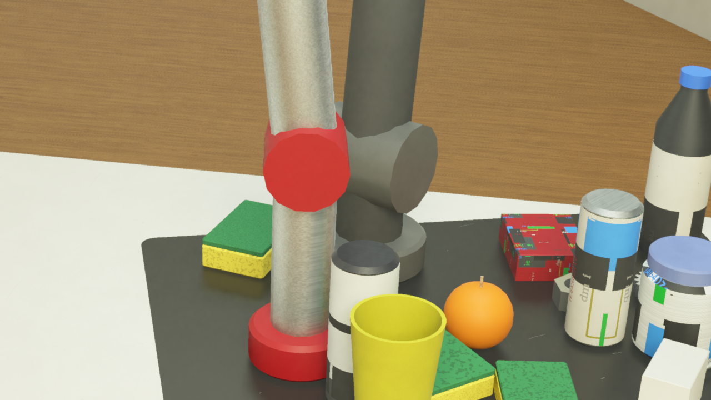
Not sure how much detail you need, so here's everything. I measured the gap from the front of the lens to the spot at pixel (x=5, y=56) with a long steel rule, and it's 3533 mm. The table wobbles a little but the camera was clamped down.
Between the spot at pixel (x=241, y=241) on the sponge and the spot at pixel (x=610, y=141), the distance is 2290 mm.
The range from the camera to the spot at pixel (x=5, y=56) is 3533 mm.
